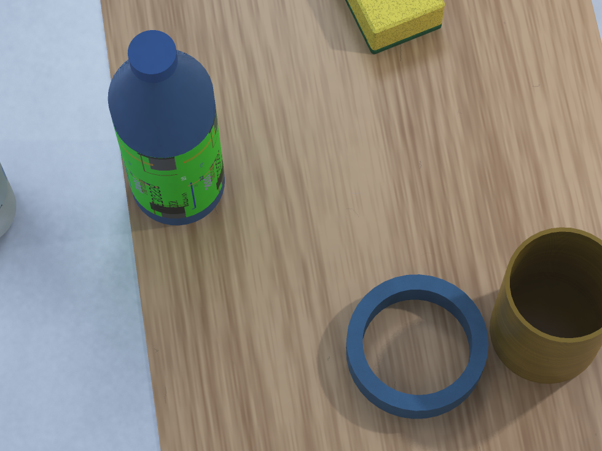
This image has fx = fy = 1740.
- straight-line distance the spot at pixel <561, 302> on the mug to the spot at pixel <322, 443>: 19.8 cm
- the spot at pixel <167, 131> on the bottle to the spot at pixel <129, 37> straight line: 22.3 cm
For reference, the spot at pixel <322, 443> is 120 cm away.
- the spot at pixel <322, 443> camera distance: 120 cm
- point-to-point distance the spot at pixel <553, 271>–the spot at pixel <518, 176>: 8.5 cm
